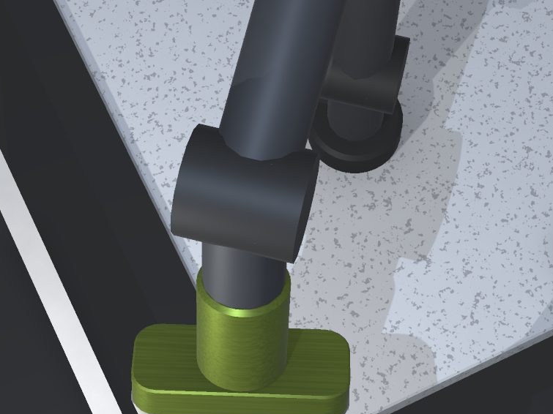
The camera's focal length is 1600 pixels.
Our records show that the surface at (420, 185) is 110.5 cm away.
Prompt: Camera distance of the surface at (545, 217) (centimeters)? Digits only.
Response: 109.6

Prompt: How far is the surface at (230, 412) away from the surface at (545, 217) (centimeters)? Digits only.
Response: 39.8

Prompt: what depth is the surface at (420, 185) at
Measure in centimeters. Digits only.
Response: 110.5

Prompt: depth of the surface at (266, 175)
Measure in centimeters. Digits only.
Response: 67.2

